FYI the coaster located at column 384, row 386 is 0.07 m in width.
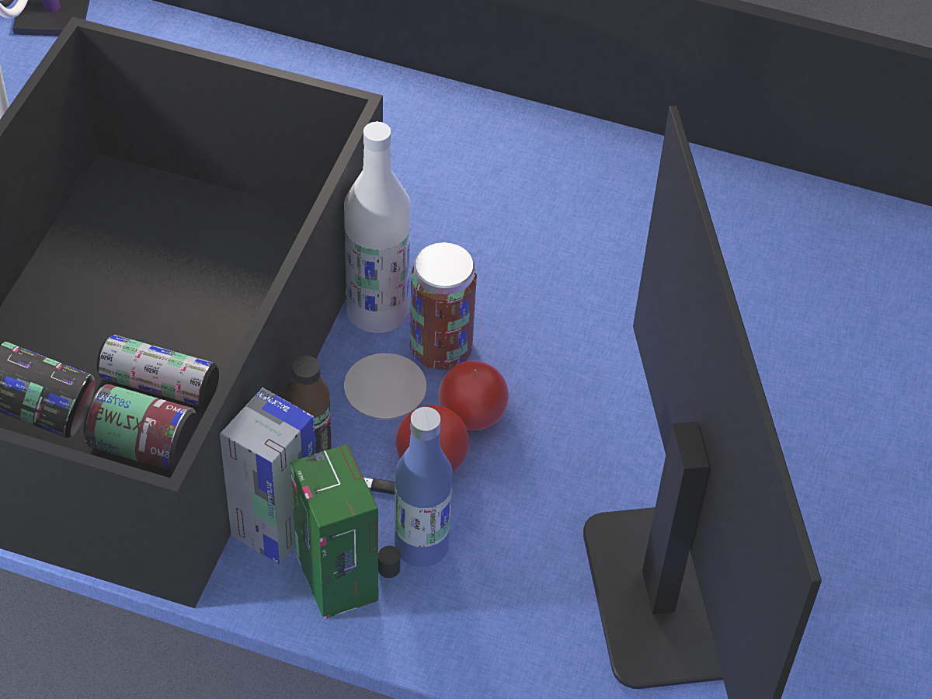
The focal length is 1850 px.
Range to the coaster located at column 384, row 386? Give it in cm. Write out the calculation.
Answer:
Physical size = 7.0 cm (given)
Opposite edges: (344, 386), (426, 386)
Apparent size = 426 - 344 = 82 px
Depth = focal length × physical size / apparent size = 1850 × 7.0 / 82 = 157.9 cm
